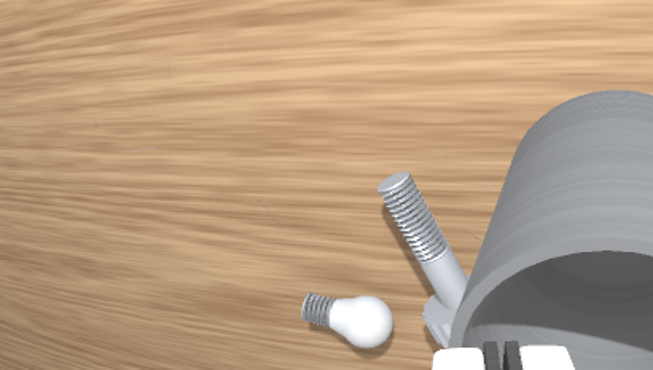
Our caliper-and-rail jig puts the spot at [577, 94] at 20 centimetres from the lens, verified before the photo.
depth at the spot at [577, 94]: 20 centimetres.
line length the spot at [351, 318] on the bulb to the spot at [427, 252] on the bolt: 5 centimetres.
